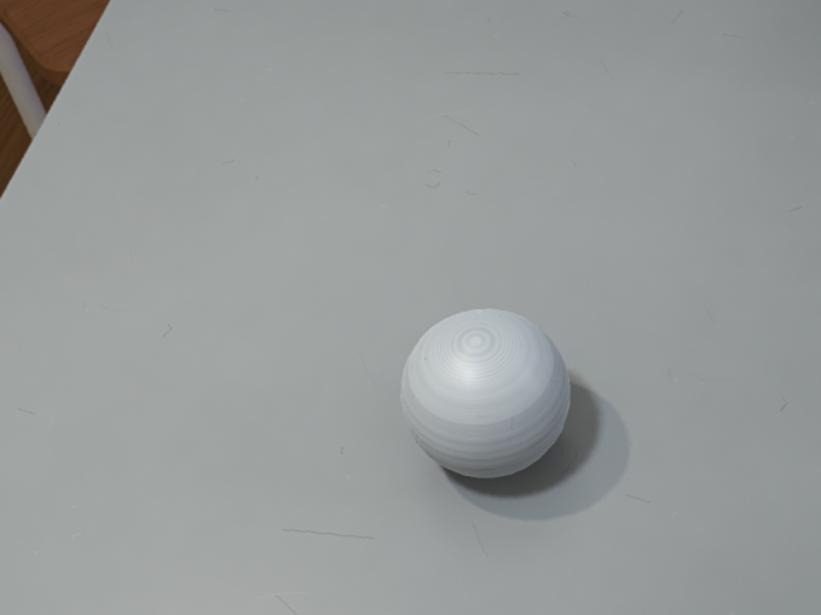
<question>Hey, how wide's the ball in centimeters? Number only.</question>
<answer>4.2</answer>
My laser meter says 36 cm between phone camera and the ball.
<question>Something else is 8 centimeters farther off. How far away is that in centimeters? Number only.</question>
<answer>44</answer>
